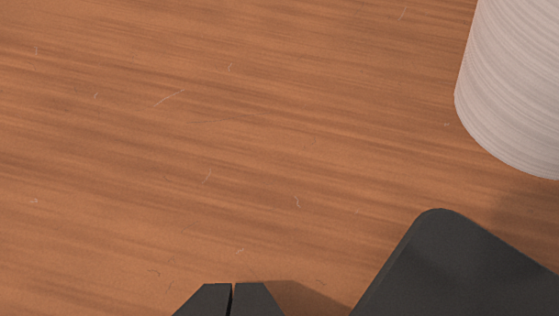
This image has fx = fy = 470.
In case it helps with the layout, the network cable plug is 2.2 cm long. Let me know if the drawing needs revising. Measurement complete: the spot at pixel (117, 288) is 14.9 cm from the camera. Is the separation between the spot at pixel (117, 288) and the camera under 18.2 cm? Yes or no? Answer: yes
